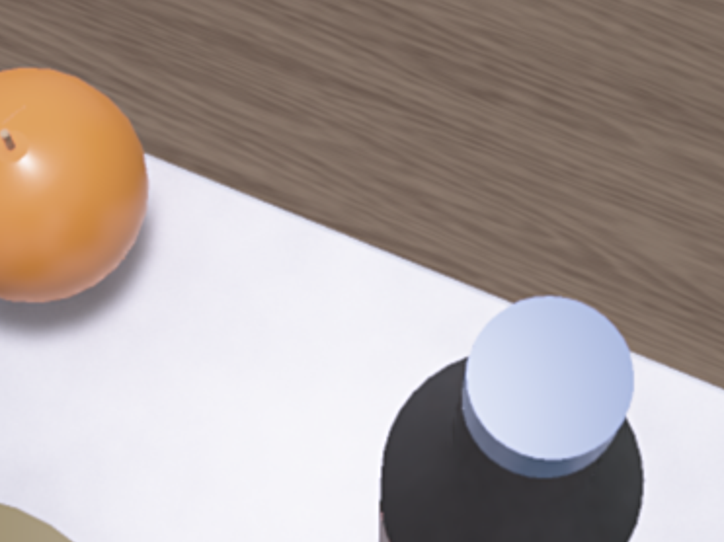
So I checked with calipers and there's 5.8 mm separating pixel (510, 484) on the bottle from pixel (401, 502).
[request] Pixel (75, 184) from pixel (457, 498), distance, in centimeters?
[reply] Approx. 18.8 cm
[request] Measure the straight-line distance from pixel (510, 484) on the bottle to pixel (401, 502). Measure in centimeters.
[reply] 5.8 mm can't be right. It looks like about 5.8 cm.
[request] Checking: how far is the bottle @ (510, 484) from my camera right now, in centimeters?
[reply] Approx. 35.3 cm
